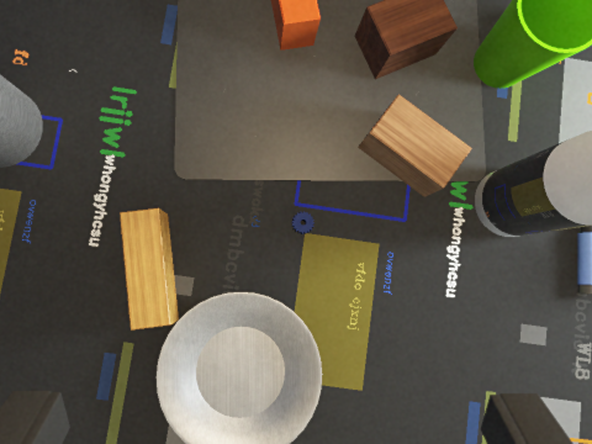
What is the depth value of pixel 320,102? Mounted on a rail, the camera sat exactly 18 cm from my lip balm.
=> 45.7 cm
